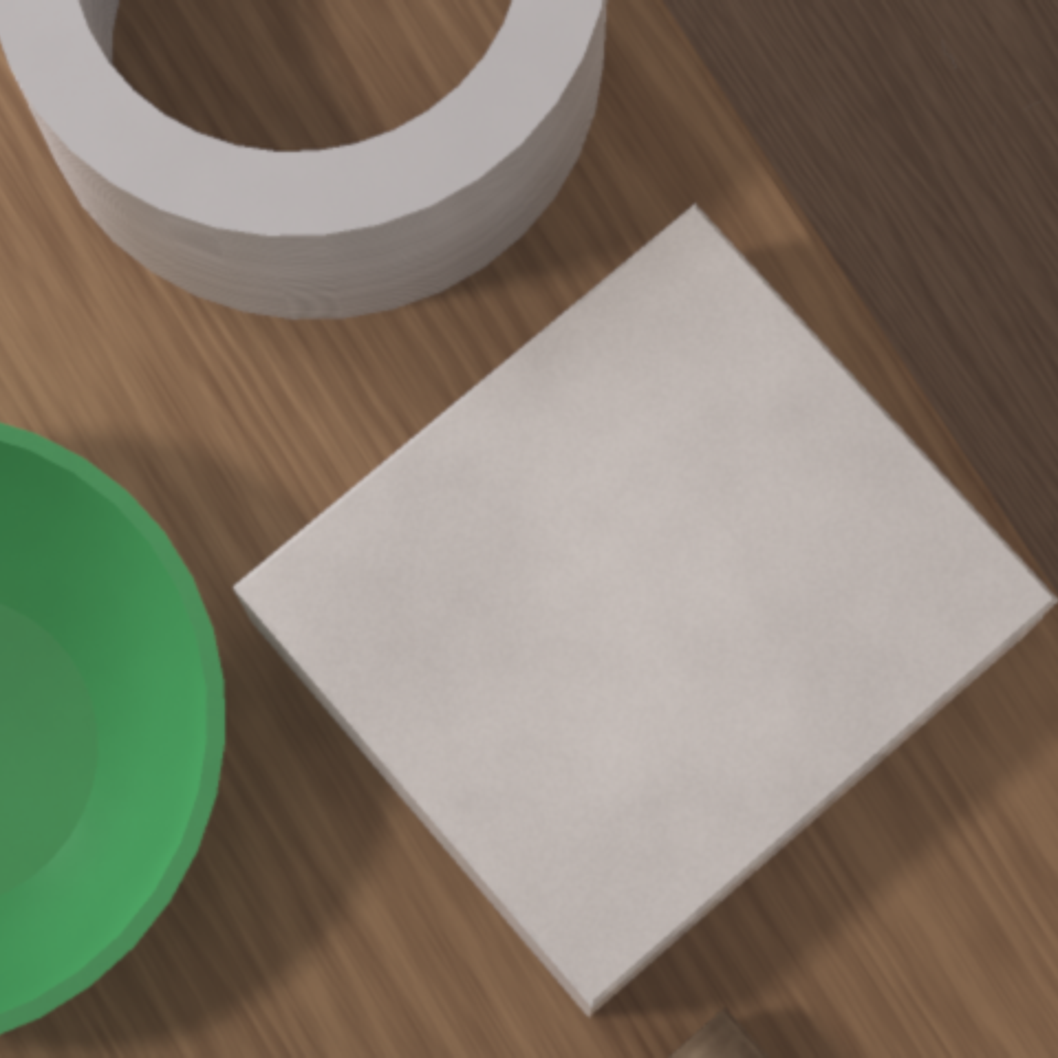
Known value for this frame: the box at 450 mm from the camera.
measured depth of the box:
450 mm
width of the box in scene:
98 mm
